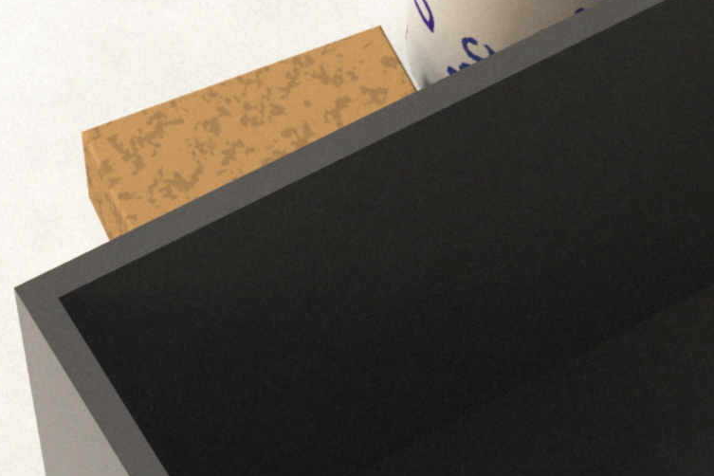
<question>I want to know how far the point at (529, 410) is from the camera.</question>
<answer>About 520 mm</answer>
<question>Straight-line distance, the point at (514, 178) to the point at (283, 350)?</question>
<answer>About 49 mm</answer>
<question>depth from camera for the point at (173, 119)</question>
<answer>About 526 mm</answer>
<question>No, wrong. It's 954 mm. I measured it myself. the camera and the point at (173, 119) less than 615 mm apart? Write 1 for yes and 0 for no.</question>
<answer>0</answer>
